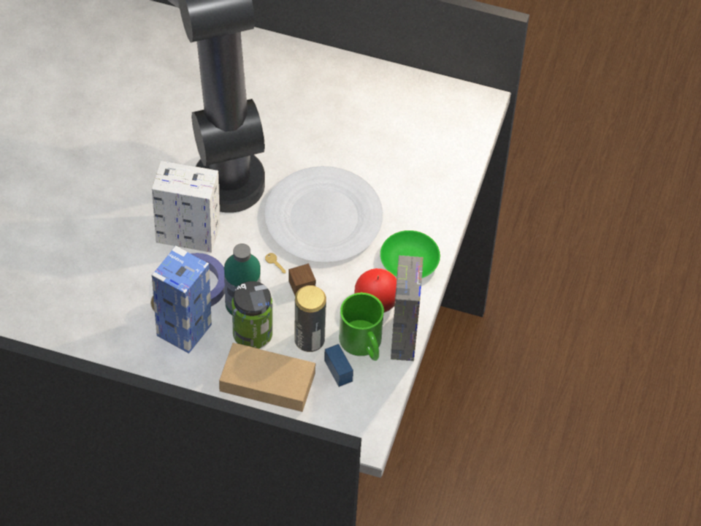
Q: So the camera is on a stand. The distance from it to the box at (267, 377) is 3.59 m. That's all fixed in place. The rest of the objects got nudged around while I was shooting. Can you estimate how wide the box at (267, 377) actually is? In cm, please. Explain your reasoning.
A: Distance from the camera: about 359.0 cm (your figure)
Endpoints: (261, 401), (273, 352)
Apparent span = sqrt((273 - 261)^2 + (401 - 352)^2) = 50 px
Focal length: about 2120 px
Real span = distance from the camera * apparent span / focal length = 359.0 * 50 / 2120 = 8.5 cm
